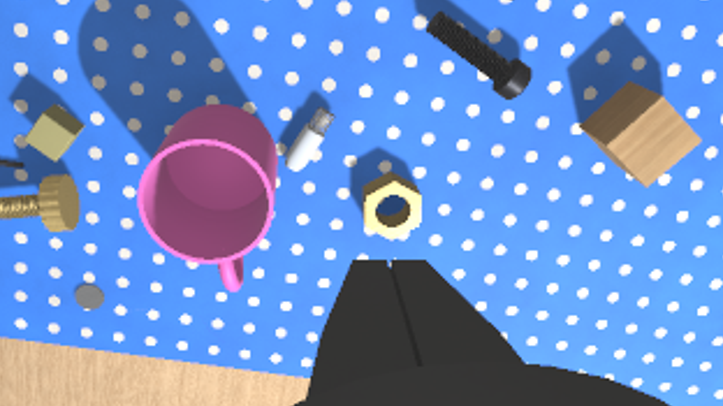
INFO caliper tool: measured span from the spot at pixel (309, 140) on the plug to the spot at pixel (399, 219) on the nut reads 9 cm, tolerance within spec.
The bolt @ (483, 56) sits 41 cm from the camera.
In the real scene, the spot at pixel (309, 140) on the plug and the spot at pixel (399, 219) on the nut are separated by 9 cm, point to point.
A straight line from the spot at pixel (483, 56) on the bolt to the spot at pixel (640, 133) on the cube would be 11 cm long.
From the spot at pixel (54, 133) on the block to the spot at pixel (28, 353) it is 116 cm.
